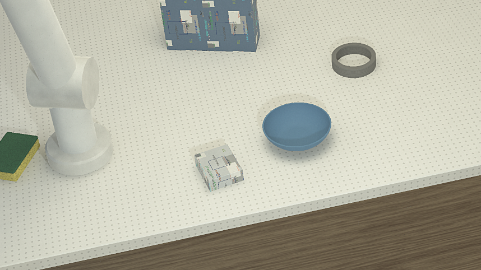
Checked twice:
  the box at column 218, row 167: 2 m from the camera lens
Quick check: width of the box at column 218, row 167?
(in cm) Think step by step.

Distance = 200.0 cm, as given
Edges: (201, 173), (237, 161)
Size in pixels = √((237 - 201)² + (173 - 161)²) = 38 px
Focal length ≈ 1030 px
Physical size = distance × size in pixels / focal length = 200.0 × 38 / 1030 = 7.4 cm
